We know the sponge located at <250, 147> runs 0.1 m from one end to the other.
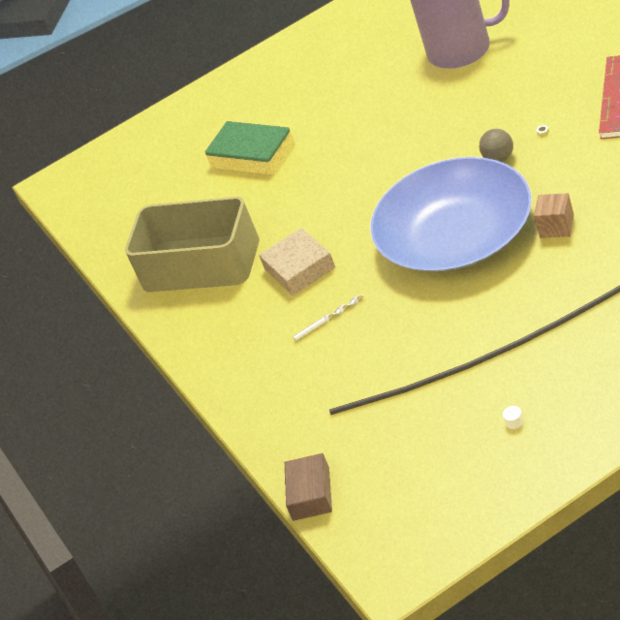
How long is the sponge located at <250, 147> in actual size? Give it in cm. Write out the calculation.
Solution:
Real span ≈ 10.0 cm (from the question)
No estimate is needed, so the answer is 10.0 cm.
